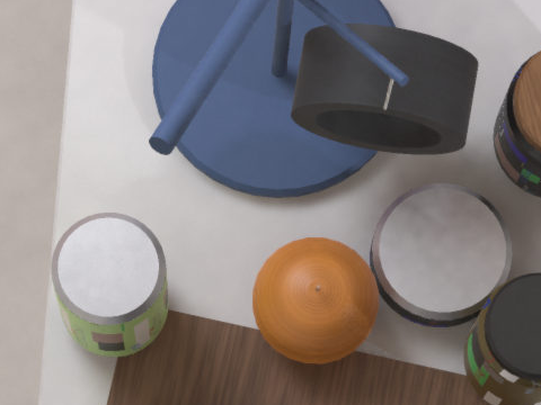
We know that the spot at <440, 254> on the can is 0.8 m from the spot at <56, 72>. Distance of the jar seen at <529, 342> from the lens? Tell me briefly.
The depth is 1.66 m.
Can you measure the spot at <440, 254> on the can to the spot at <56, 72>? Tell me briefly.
0.8 m, as you mentioned.
